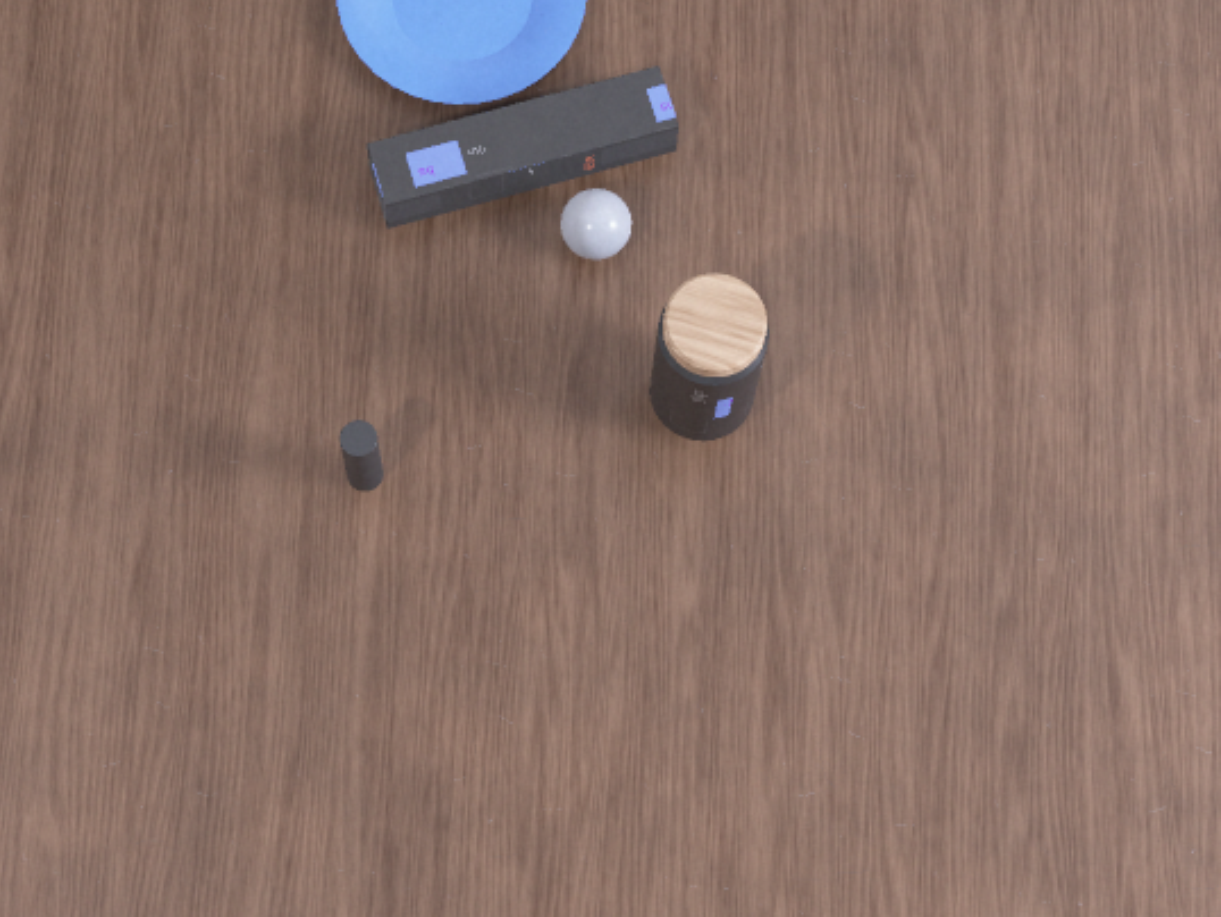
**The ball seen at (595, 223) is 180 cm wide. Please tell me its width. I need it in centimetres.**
180 cm can't be right. It looks like about 4 cm.

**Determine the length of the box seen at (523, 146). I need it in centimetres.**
Approx. 19 cm

